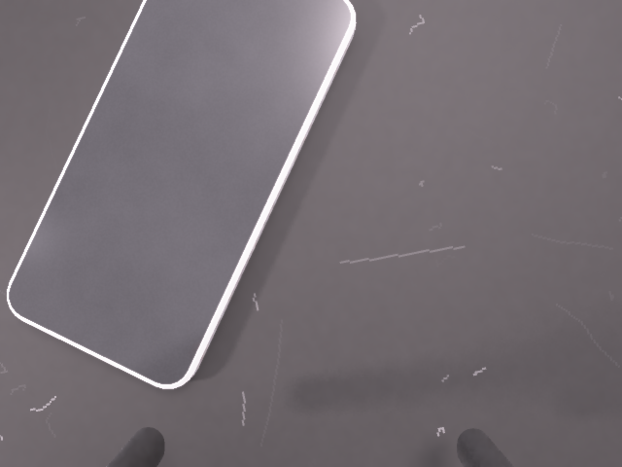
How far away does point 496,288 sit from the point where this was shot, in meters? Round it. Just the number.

0.16

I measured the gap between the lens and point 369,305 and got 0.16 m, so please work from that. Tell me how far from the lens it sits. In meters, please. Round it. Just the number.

0.16

